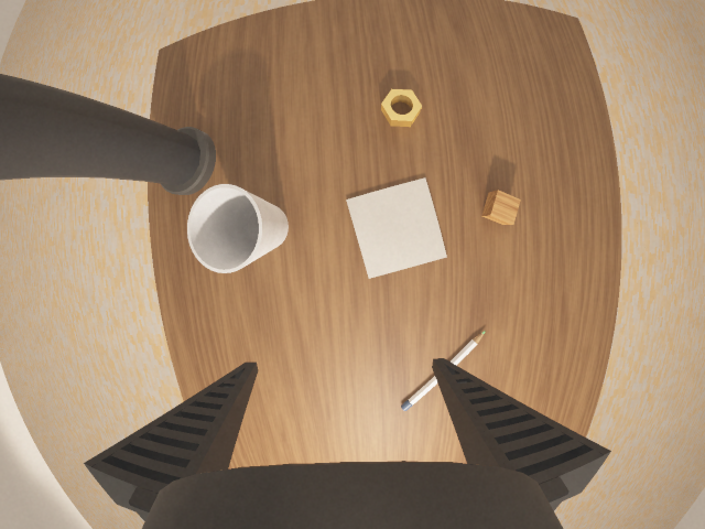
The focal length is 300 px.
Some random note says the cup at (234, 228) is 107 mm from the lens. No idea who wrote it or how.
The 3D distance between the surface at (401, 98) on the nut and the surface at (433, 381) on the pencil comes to 335 mm.
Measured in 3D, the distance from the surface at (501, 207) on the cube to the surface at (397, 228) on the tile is 117 mm.
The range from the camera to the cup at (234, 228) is 308 mm.
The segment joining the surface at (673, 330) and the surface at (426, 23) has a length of 1897 mm.
